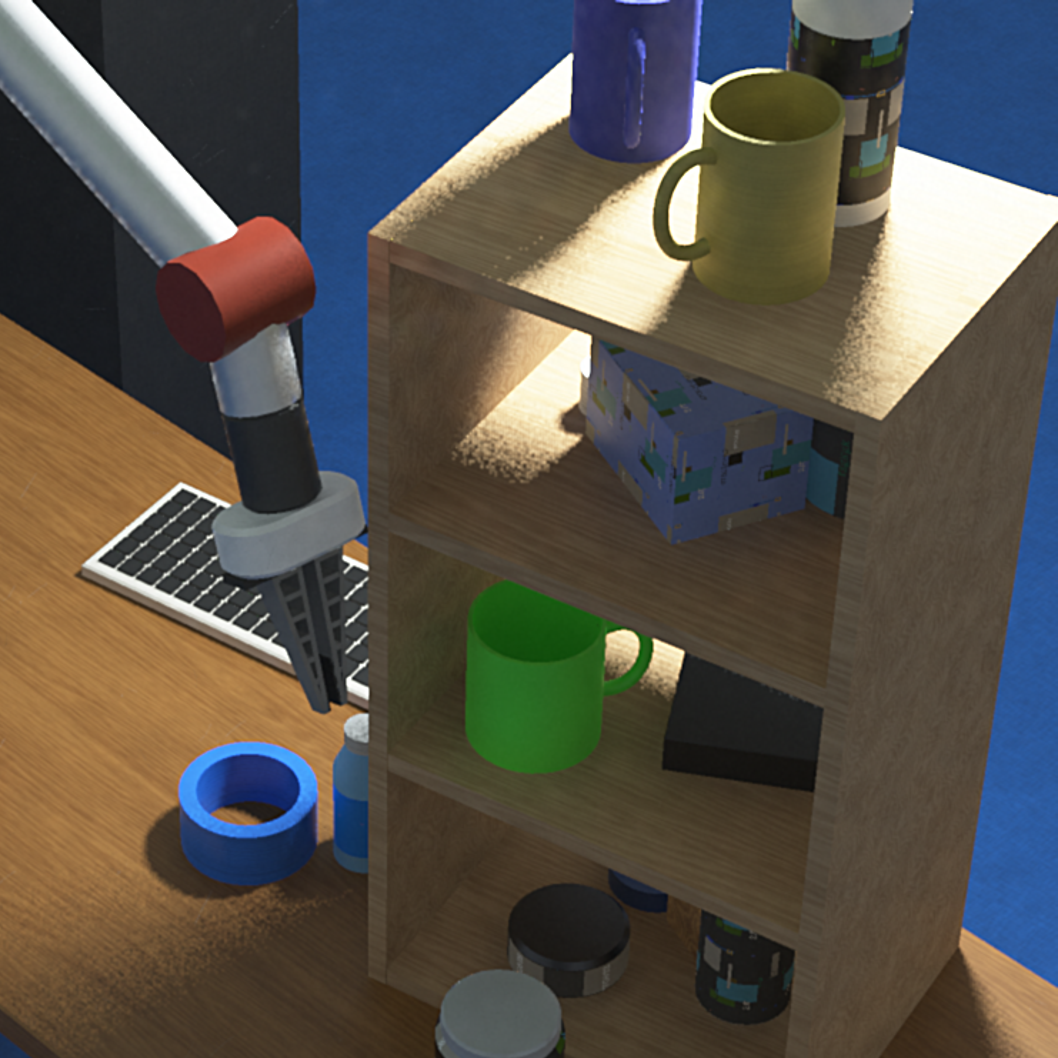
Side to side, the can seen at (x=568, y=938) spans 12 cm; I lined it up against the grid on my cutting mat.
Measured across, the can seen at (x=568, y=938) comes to 12 cm.
